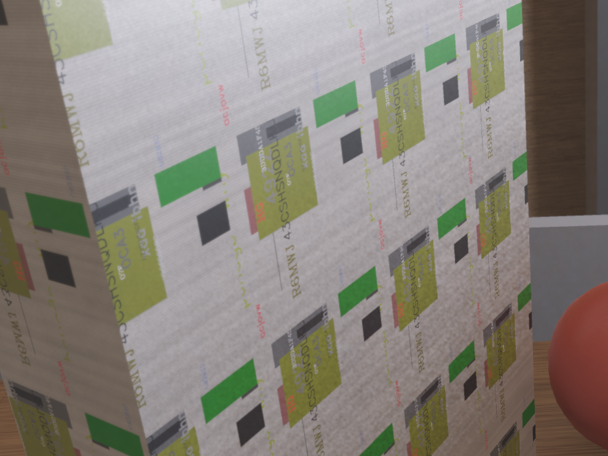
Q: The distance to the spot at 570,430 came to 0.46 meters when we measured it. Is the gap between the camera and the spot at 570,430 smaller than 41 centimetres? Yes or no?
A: no
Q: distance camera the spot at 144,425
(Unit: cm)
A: 21.6
